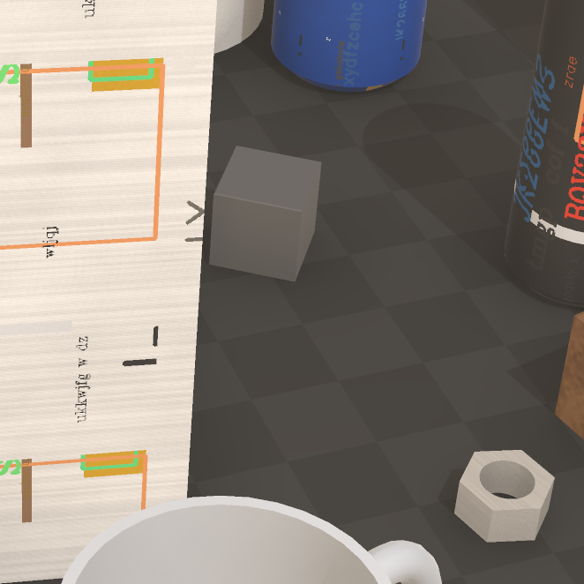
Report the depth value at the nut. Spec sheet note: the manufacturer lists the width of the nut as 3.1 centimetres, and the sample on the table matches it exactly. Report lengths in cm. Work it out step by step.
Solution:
True span ≈ 3.1 cm (as stated)
Opposite edges: (459, 487), (549, 505)
Span in pixels = sqrt((549 - 459)^2 + (505 - 487)^2) = 92 px
Focal length ≈ 2120 px
Depth = focal length * true span / span in pixels = 2120 * 3.1 / 92 = 71.4 cm
